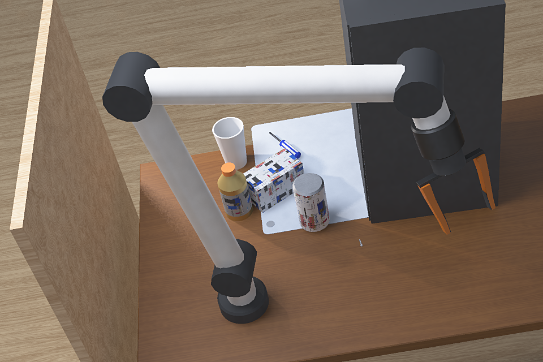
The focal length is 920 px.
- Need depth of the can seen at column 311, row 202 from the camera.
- 1.91 metres
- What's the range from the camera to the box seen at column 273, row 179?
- 2.01 metres
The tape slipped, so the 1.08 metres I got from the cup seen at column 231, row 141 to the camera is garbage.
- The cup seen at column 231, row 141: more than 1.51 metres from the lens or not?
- yep
